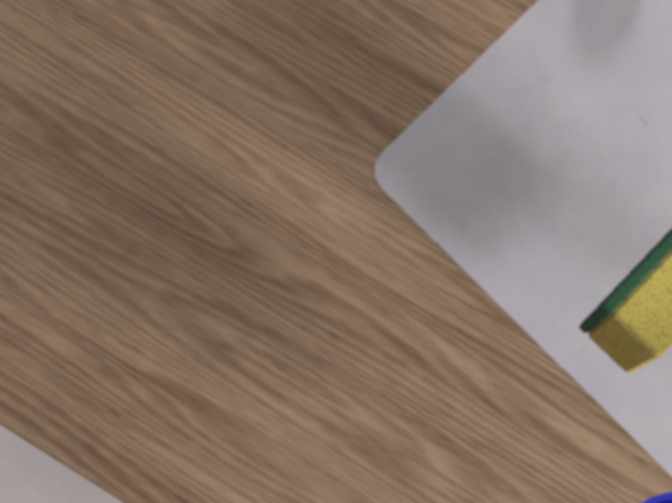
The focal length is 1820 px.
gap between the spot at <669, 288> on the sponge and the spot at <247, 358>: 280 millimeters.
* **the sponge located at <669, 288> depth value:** 854 millimeters
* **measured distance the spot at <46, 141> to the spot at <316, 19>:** 172 millimeters
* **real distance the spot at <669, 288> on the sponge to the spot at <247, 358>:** 280 millimeters
